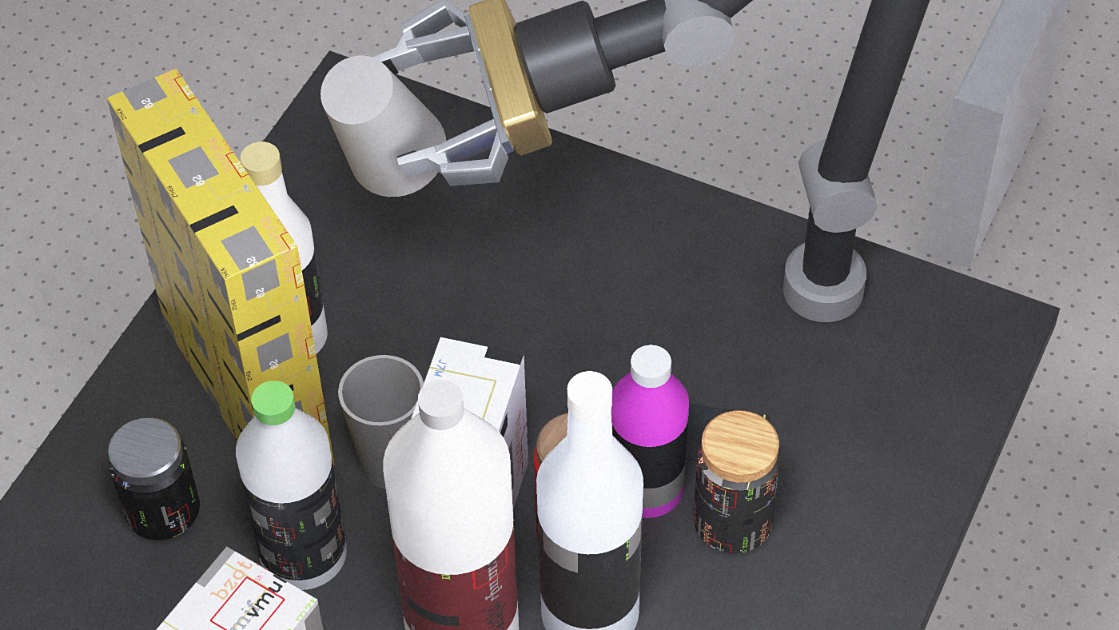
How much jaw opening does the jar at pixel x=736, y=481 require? roughly 0.06m
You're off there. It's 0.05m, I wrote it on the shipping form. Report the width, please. 0.05m
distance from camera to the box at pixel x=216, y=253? Depth: 1.31m.
